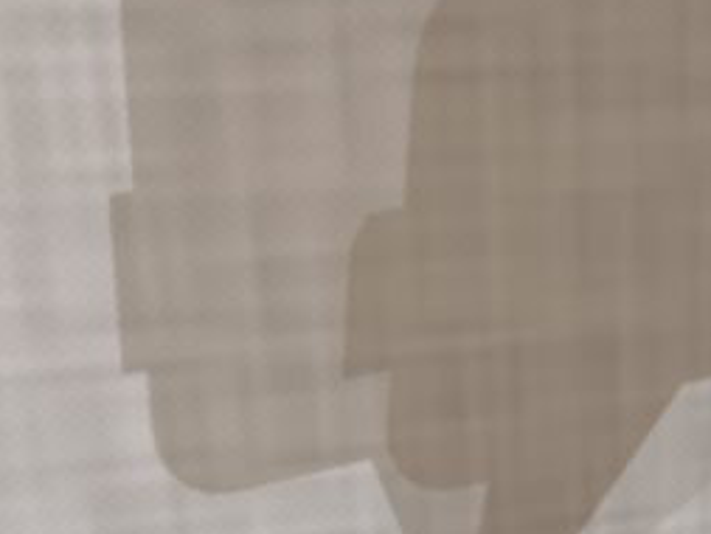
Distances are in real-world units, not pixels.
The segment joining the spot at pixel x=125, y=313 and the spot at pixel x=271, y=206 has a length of 2.5 cm.
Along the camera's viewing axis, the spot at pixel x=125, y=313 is 10.5 cm out.
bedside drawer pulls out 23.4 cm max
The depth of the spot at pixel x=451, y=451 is 10.9 cm.
